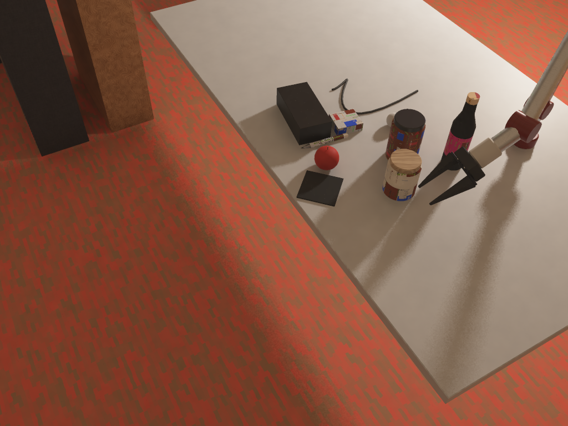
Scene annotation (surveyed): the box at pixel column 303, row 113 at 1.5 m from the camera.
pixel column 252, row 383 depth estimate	1.9 m
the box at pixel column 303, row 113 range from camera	1.5 m
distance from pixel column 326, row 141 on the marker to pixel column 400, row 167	0.3 m
